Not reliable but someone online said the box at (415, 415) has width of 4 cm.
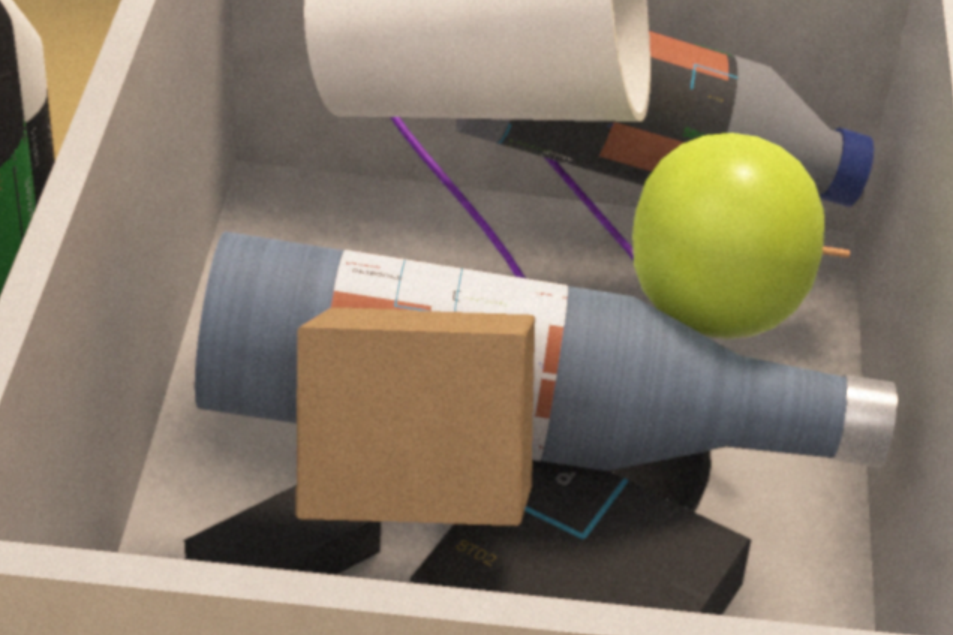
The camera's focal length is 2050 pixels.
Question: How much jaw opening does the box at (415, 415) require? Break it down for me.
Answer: Distance from the camera ~ 60.5 cm
Opposite edges: (298, 412), (533, 419)
Size in pixels = sqrt((533 - 298)**2 + (419 - 412)**2) = 235 px
True size = distance from the camera * size in pixels / focal length = 60.5 * 235 / 2050 = 6.9 cm
